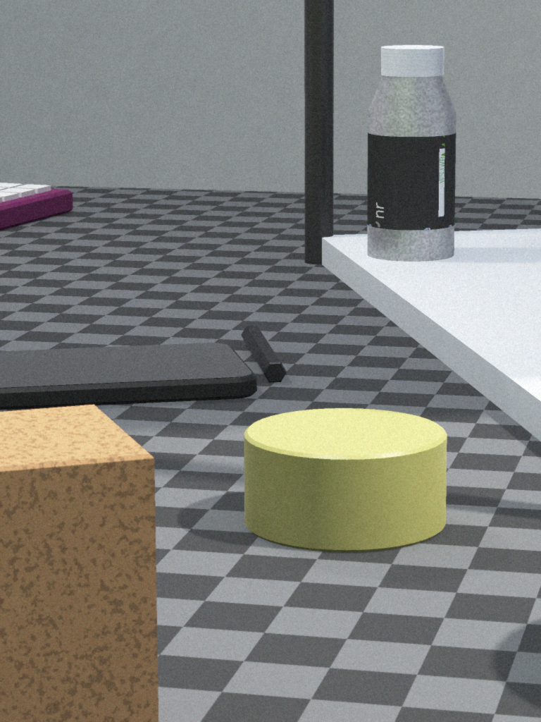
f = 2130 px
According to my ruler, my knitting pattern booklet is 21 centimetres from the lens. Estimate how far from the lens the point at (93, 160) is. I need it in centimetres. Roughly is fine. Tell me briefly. Looks like 347 centimetres.
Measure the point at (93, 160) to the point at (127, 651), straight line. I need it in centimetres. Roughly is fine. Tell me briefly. About 308 centimetres.
